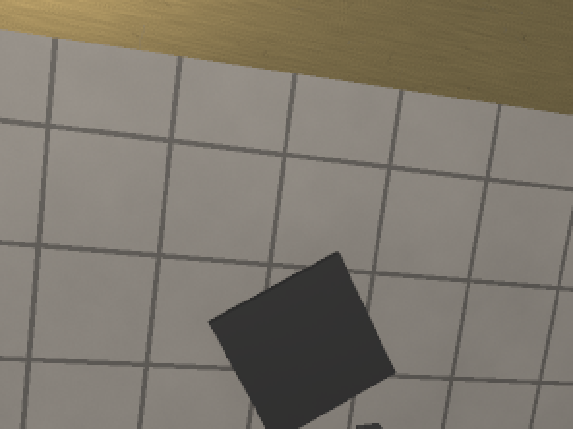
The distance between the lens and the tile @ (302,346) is 27 centimeters.
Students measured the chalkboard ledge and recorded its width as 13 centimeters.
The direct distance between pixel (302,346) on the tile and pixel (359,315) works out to 3 centimeters.
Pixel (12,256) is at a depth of 23 centimeters.
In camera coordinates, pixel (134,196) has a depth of 24 centimeters.
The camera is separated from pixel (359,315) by 27 centimeters.
